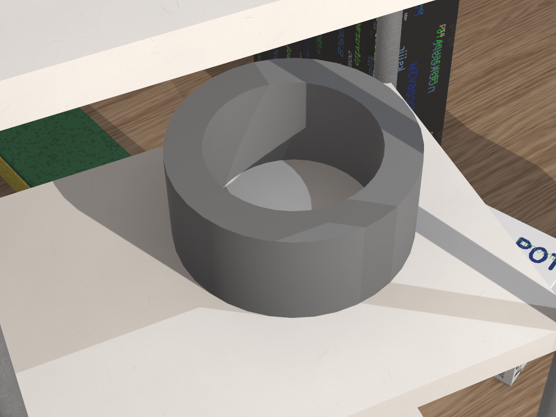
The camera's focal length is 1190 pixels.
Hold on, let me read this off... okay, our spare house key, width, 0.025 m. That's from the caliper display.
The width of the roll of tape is 0.103 m.
